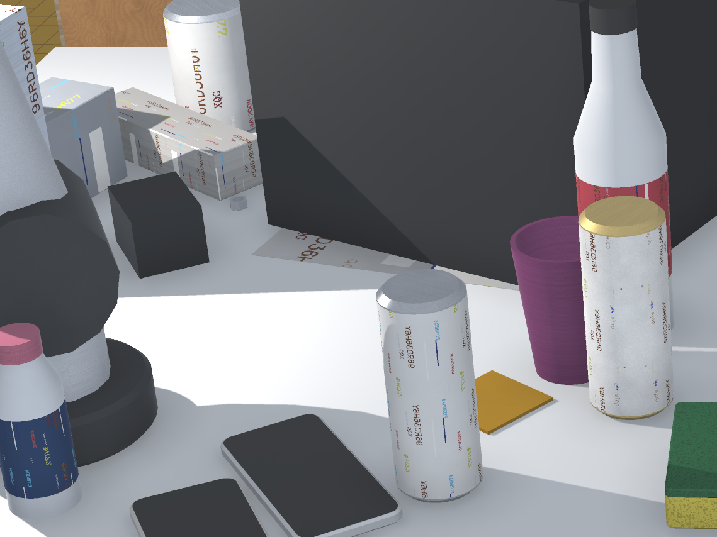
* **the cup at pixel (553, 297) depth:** 1.4m
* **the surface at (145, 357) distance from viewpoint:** 1.5m
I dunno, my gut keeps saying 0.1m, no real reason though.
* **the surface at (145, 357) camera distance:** 1.5m
